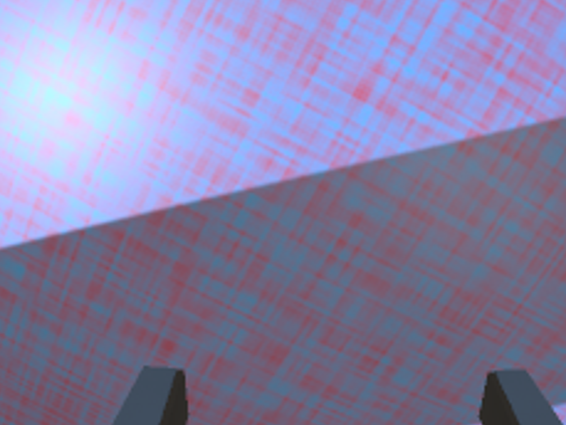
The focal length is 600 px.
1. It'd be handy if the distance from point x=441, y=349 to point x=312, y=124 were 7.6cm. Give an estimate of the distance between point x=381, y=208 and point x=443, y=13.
around 5.7cm
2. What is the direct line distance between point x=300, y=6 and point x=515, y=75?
around 6.1cm
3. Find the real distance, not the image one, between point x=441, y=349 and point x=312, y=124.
around 8.3cm
